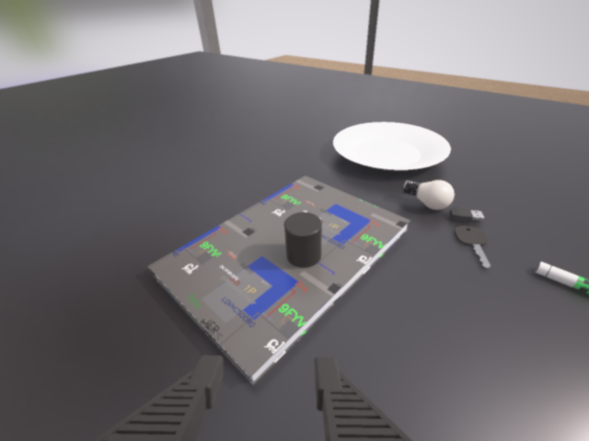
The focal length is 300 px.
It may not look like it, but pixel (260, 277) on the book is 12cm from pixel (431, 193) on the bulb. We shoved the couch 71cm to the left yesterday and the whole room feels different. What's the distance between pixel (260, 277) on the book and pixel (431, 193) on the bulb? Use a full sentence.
Taking depth into account, pixel (260, 277) on the book and pixel (431, 193) on the bulb are 12cm apart.
